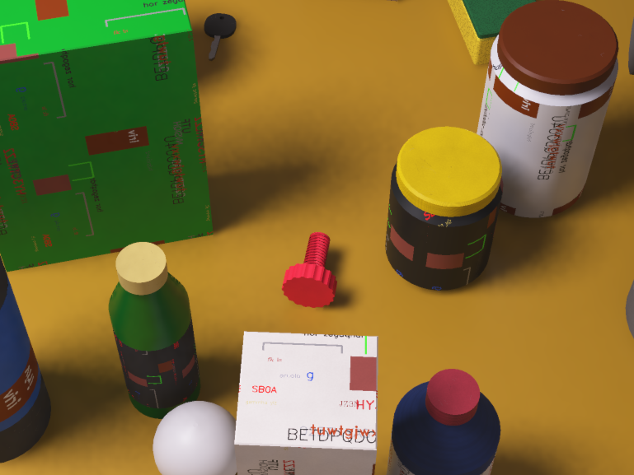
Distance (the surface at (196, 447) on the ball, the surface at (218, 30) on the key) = 43 centimeters
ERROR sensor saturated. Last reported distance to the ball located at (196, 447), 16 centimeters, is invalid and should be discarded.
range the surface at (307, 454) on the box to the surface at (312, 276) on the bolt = 26 centimeters
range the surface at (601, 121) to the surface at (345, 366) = 34 centimeters
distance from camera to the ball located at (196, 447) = 76 centimeters
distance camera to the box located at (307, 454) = 62 centimeters
